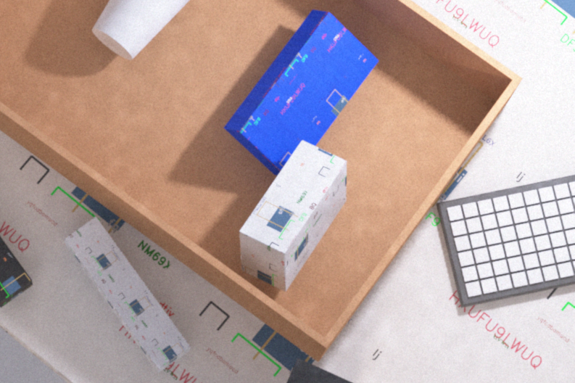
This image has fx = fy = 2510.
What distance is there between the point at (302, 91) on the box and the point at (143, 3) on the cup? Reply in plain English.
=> Around 0.7 ft, point to point.
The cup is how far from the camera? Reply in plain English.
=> It's roughly 9.9 ft from the lens.
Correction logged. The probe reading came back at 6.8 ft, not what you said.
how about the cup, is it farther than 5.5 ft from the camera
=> yes
